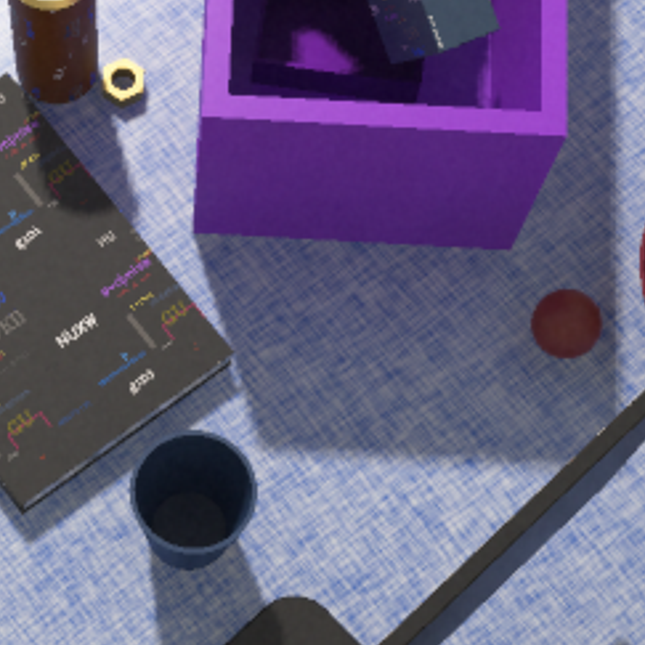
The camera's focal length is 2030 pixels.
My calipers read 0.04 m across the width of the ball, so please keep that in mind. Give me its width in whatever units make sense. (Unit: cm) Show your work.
Physical size ~ 4.0 cm (given)
There's nothing to calculate: the width is 4.0 cm.
